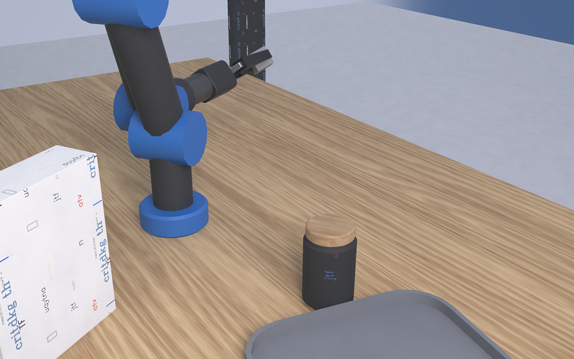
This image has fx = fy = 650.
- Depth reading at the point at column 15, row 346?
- I'd say 645 millimetres.
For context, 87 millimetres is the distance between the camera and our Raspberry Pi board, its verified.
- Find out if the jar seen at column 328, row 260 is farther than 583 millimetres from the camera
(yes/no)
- yes
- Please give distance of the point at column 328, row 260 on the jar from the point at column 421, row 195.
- Roughly 382 millimetres in a straight line.
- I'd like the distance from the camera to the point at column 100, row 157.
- The camera is 1218 millimetres from the point at column 100, row 157.
